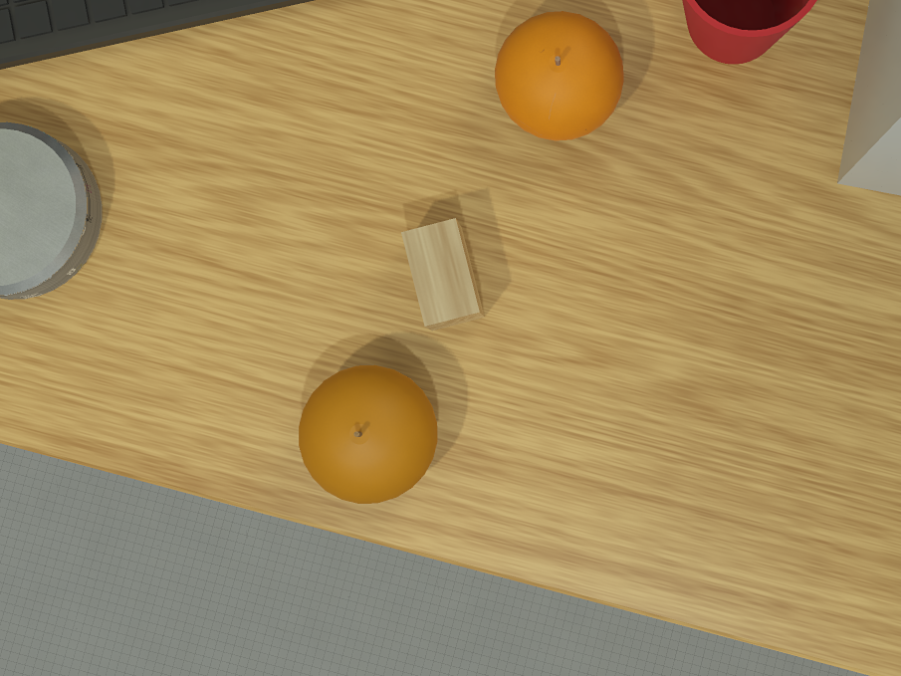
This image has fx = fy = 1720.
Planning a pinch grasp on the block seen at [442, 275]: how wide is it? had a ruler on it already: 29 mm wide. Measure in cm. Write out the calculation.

Real span ≈ 2.9 cm, as given
No estimate is needed, so the answer is 2.9 cm.
